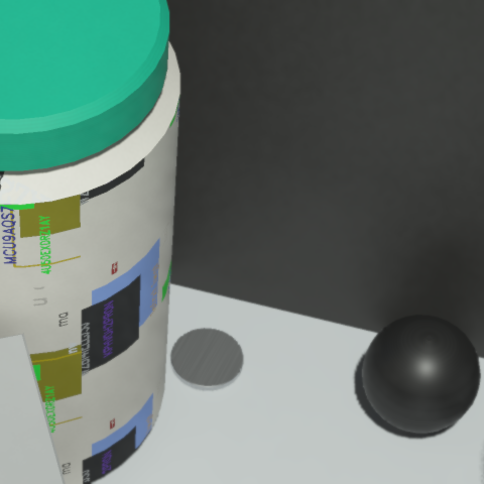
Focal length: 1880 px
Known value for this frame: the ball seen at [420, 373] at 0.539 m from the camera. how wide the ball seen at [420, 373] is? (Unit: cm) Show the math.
Depth = 53.9 cm (as stated)
Opposite edges: (362, 373), (480, 373)
Size in pixels = 480 - 362 = 118 px
Real size = depth * size in pixels / focal length = 53.9 * 118 / 1880 = 3.4 cm
